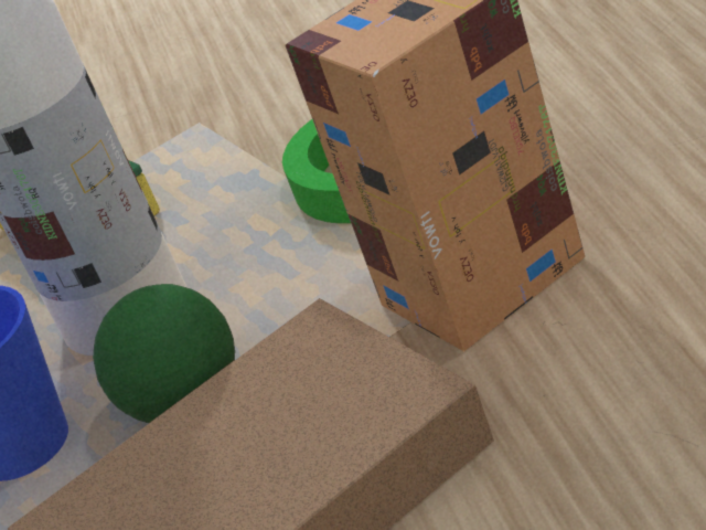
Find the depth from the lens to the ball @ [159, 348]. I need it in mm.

704

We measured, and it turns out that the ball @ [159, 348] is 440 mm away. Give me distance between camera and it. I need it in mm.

440

